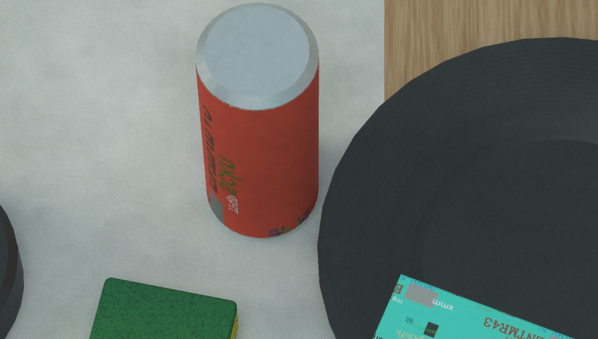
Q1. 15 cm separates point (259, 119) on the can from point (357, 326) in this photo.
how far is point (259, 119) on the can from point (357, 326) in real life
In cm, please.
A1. 15 cm

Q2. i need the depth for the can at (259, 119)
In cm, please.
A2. 125.2 cm

